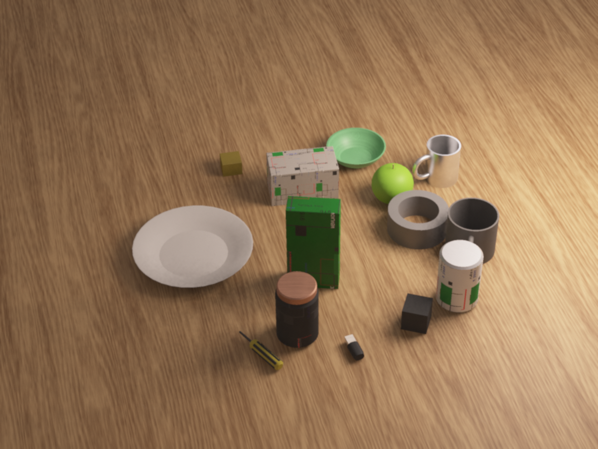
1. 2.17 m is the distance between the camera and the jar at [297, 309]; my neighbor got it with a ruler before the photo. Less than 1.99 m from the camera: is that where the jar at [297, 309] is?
no
